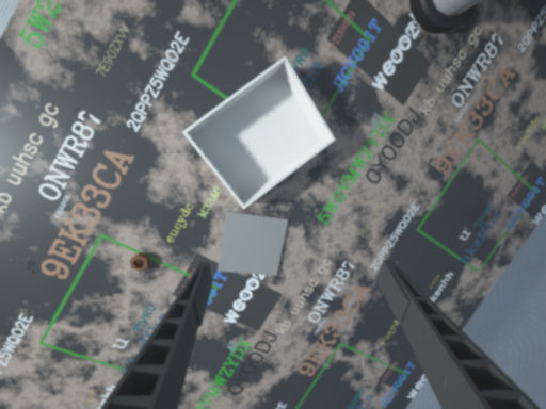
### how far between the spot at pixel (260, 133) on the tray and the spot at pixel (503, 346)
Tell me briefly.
Around 93.9 inches.

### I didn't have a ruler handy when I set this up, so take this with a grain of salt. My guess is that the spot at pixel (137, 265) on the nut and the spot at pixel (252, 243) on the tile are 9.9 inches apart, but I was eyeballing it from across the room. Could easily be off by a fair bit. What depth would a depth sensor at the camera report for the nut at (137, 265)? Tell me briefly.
Depth: 12.2 inches.

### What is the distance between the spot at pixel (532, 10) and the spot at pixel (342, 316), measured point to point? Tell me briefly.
It's about 20.7 inches.

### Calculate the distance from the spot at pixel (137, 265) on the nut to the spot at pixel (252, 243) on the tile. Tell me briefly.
Close to 5.8 inches.

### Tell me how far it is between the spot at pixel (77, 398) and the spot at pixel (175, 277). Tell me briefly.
I get 8.6 inches.

